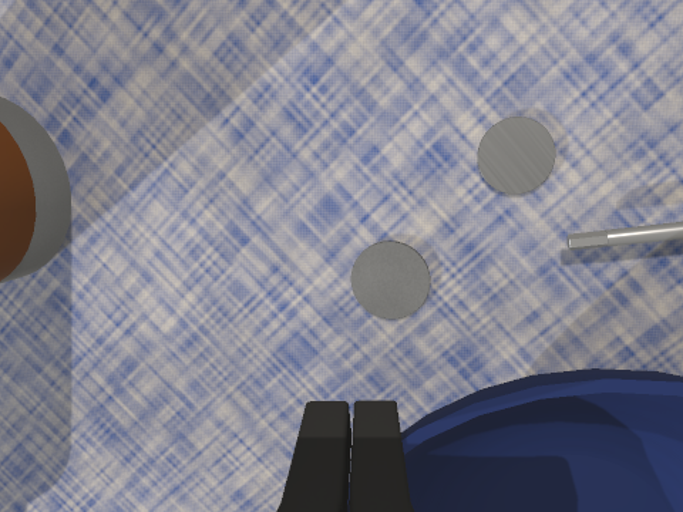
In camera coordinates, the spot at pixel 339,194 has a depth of 160mm.
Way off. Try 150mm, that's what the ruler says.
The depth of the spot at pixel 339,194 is 150mm.
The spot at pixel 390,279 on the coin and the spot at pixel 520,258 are 38mm apart.
